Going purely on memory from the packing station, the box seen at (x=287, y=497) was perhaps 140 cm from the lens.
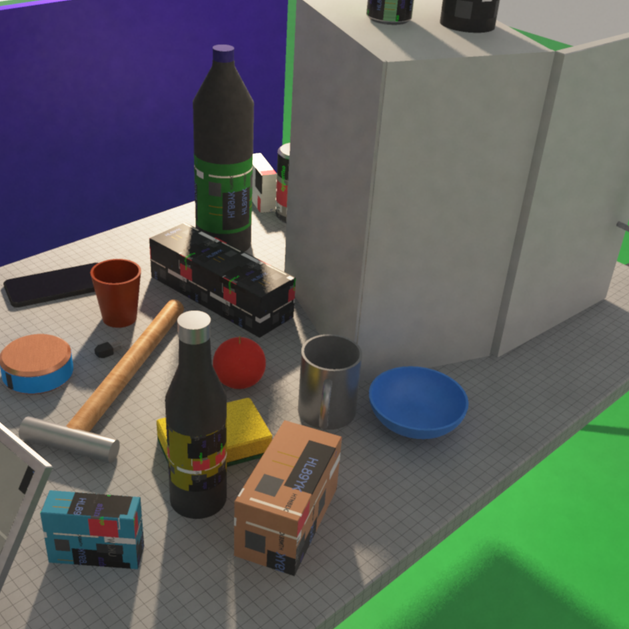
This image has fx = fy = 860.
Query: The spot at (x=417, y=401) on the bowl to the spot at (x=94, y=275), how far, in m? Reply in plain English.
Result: The segment joining the spot at (x=417, y=401) on the bowl and the spot at (x=94, y=275) has a length of 0.457 metres.
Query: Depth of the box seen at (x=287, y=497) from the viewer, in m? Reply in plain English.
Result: The box seen at (x=287, y=497) has a depth from the camera of 0.82 metres.
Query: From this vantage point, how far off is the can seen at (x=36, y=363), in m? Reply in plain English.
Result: The z-distance from the camera to the can seen at (x=36, y=363) is 1.035 metres.
